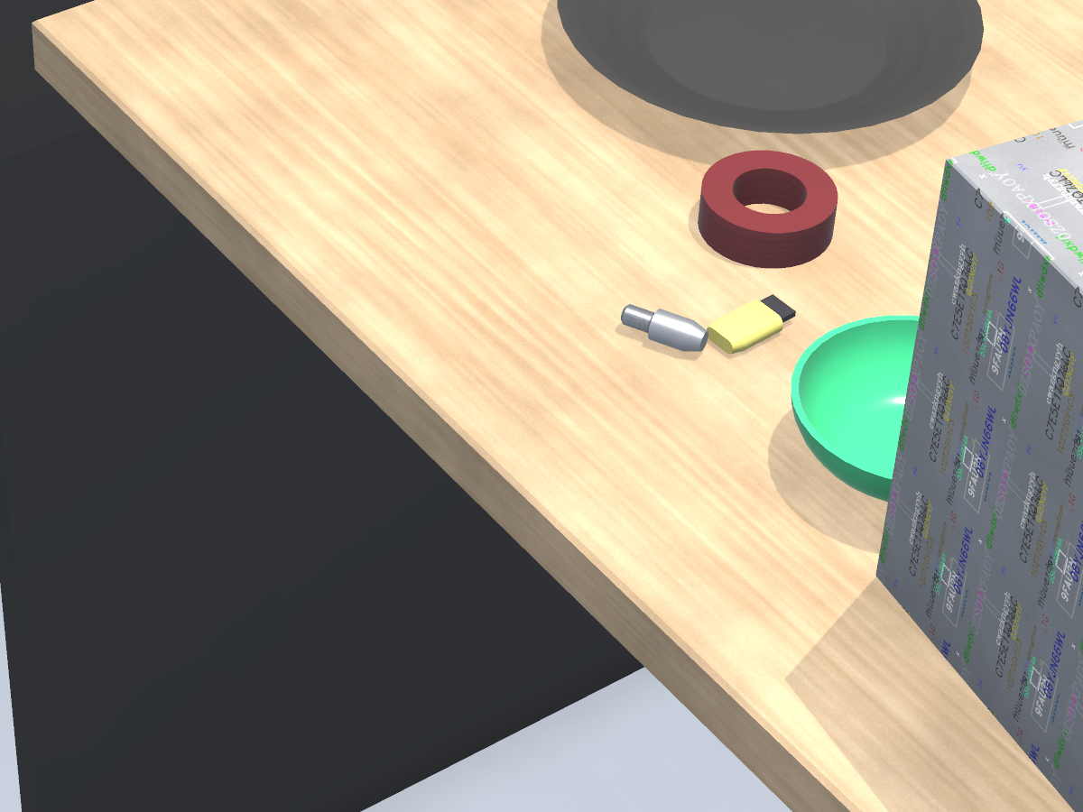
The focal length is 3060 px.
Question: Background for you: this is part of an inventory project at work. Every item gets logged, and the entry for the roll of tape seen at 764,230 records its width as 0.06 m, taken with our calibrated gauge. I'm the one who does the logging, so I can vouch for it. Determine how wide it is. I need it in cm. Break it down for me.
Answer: Real span = 6.0 cm, as given
No estimate is needed, so the answer is 6.0 cm.
